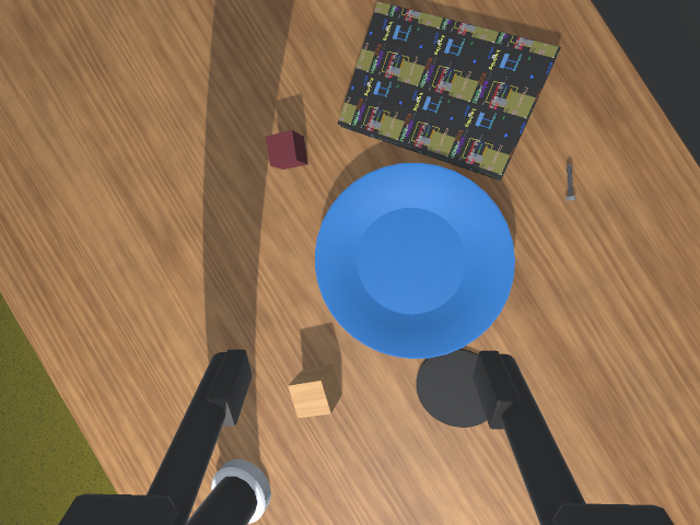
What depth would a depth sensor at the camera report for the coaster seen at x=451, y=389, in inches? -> 15.9 inches
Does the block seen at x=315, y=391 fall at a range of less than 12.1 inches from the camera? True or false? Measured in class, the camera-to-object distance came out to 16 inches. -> False
